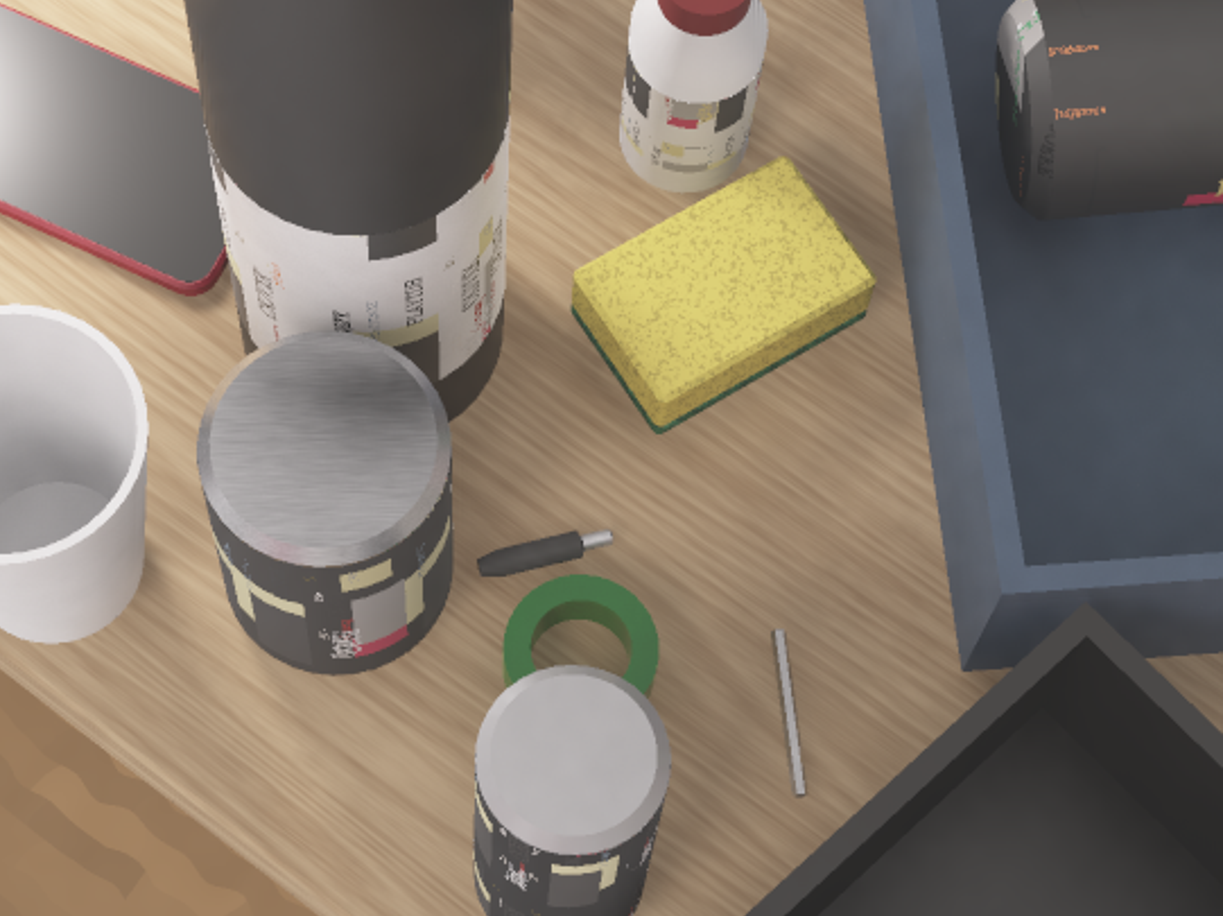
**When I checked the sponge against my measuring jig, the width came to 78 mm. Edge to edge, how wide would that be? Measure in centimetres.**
7.8 cm.

